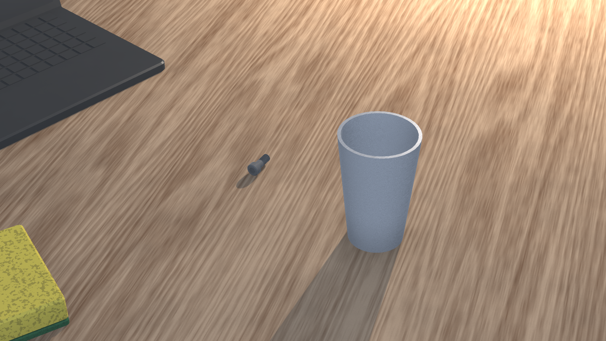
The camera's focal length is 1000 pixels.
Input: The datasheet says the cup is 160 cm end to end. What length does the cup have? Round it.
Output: About 12 cm, going by the photo. Is 160 cm a typo?
